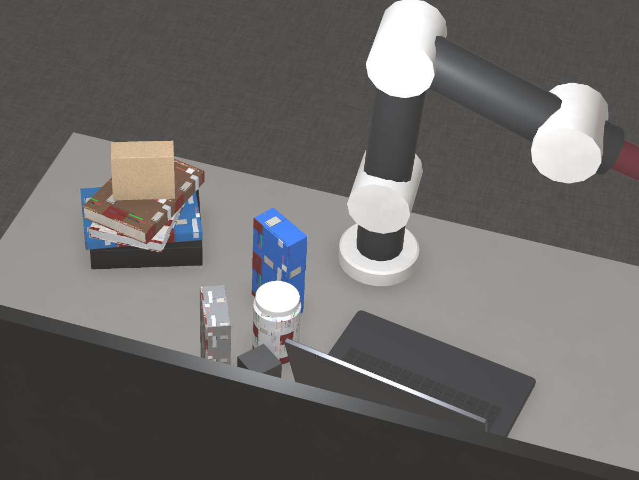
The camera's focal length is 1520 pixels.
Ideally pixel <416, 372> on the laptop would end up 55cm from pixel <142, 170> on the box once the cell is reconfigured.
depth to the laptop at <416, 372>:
242cm
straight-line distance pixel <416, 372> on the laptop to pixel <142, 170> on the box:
56cm
